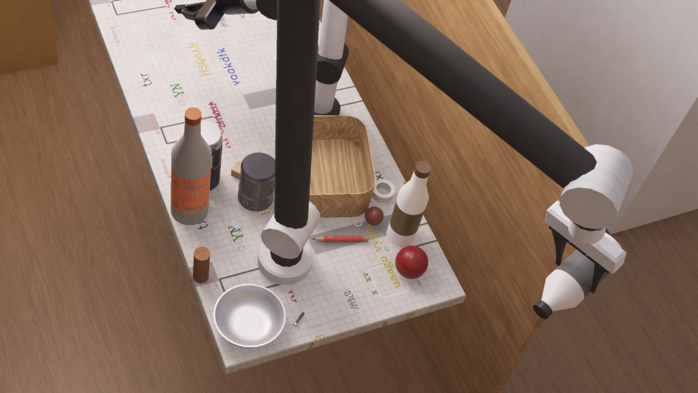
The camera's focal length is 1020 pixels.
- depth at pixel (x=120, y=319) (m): 2.88
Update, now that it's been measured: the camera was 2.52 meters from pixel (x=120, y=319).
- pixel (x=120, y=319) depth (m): 2.52
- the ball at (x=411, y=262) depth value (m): 1.76
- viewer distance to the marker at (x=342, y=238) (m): 1.82
